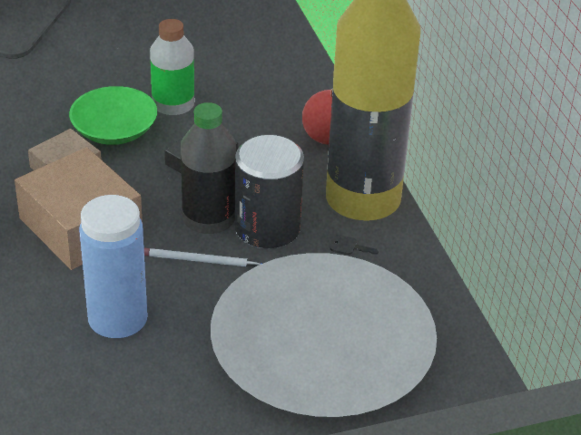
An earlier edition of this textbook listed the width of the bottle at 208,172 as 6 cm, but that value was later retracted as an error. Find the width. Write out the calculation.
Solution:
Distance from the camera ≈ 145.7 cm
Endpoints: (182, 168), (234, 168)
Span in the image = 234 − 182 = 52 px
Focal length ≈ 1340 px
Actual span = distance from the camera × span in the image / focal length = 145.7 × 52 / 1340 = 5.7 cm
